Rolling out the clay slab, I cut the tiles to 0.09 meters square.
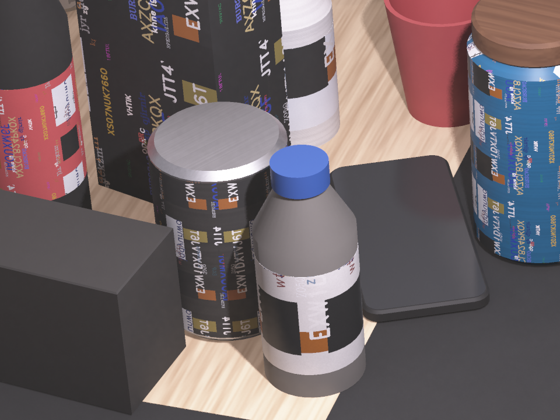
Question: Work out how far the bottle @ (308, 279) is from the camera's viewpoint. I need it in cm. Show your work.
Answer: Physical size ≈ 13.7 cm
Endpoints: (298, 144), (317, 396)
Size in pixels = √((317 − 298)² + (396 − 144)²) = 253 px
Focal length ≈ 2980 px
Distance = focal length × physical size ÷ size in pixels = 2980 × 13.7 ÷ 253 = 161.4 cm
